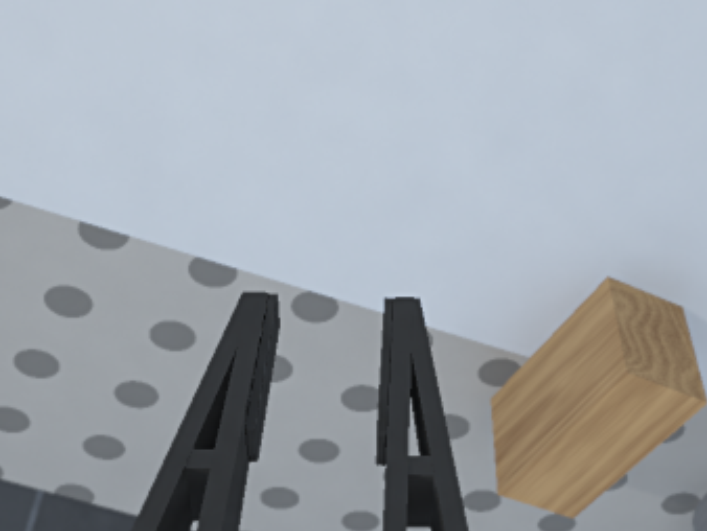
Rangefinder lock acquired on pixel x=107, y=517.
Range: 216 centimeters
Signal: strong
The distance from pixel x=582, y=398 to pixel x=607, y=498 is 19 centimeters.
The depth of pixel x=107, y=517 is 216 centimeters.
